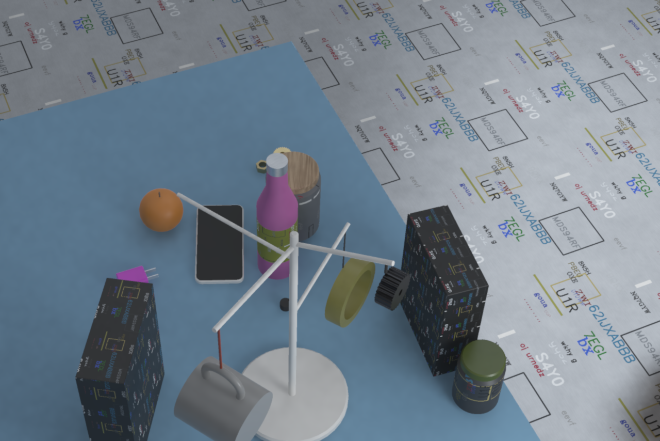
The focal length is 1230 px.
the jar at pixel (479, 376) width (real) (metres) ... 0.06
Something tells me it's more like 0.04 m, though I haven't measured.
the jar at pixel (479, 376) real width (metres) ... 0.06
